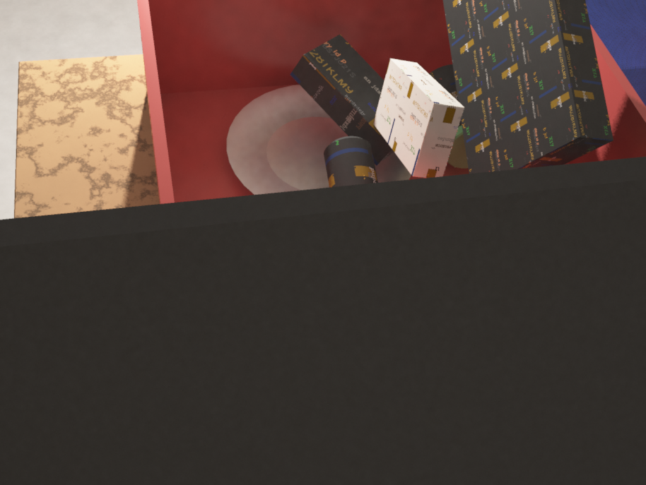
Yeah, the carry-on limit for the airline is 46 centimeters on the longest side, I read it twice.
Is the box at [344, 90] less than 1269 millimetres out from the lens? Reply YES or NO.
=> YES
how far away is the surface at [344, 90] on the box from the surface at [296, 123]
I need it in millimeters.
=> 122 millimetres
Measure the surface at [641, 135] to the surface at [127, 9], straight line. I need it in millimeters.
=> 2130 millimetres
